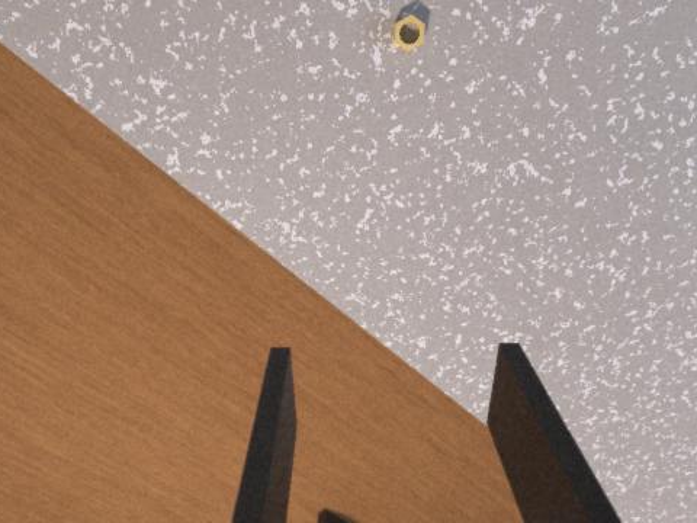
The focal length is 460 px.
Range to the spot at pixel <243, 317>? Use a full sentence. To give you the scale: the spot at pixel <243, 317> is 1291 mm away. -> The camera sees the spot at pixel <243, 317> at a depth of 1291 mm.
